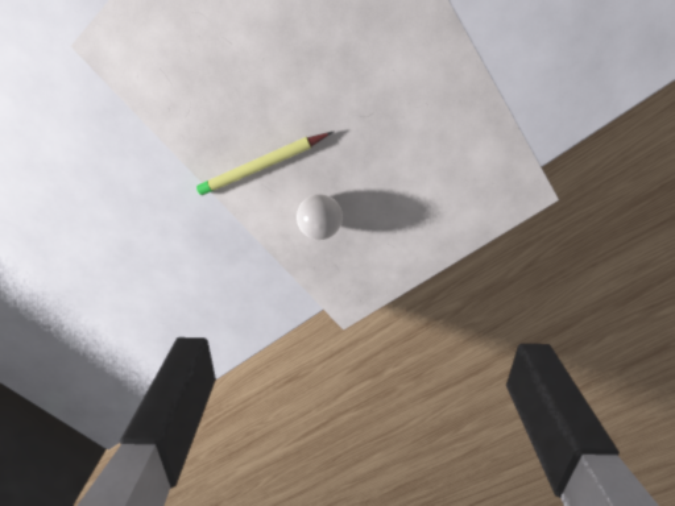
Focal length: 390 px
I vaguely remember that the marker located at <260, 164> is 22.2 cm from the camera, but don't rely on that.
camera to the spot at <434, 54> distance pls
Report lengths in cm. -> Roughly 32.2 cm.
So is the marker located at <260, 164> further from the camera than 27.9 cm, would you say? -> Yep.
